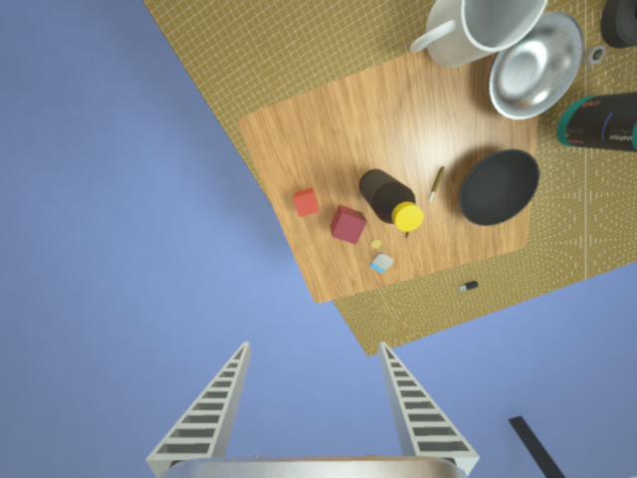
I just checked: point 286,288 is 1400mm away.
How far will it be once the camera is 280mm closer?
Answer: 1120mm
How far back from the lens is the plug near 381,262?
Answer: around 483mm
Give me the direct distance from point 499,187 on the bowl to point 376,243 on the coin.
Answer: around 237mm
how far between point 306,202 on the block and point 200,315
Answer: around 1405mm
